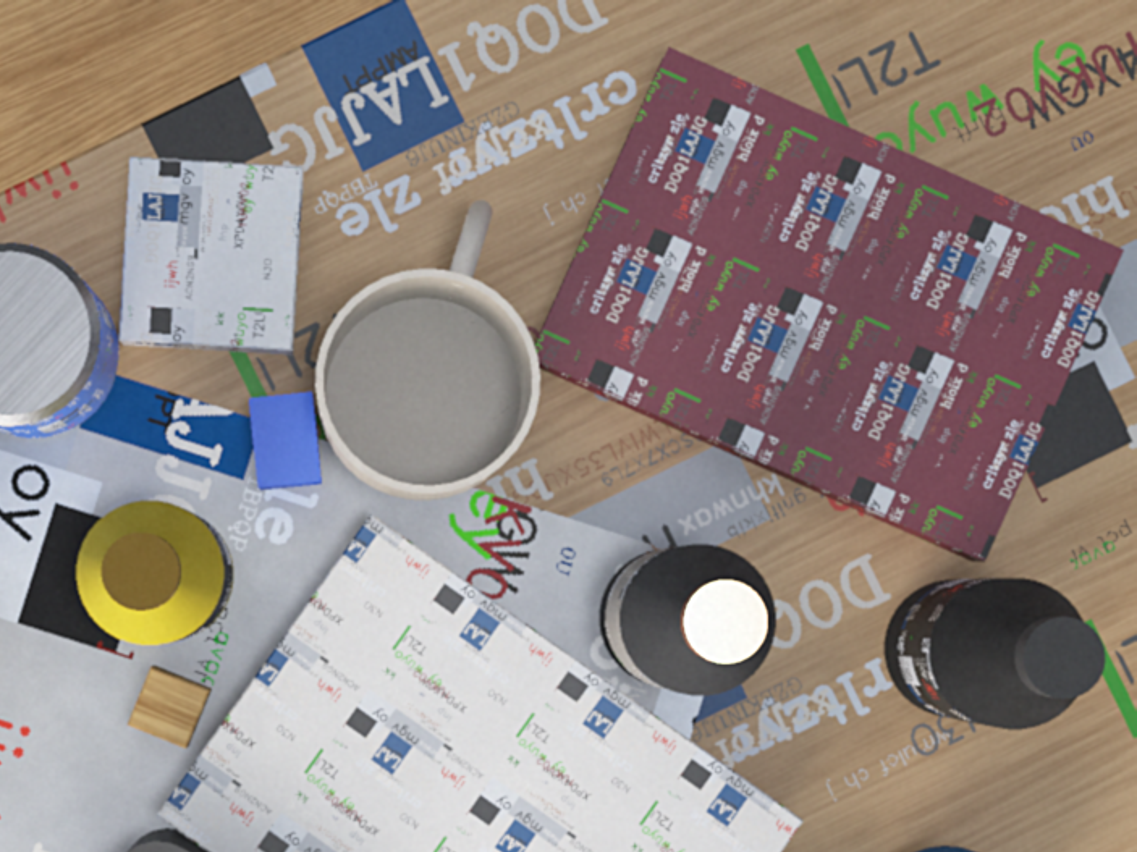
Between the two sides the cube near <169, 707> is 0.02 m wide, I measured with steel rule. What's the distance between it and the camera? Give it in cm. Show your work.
True size = 2.0 cm, as given
Edge pixels: (139, 694), (199, 718)
Size in the image = √((199 − 139)² + (718 − 694)²) = 65 px
Focal length ≈ 3350 px
Distance = focal length × true size ÷ size in the image = 3350 × 2.0 ÷ 65 = 103.1 cm
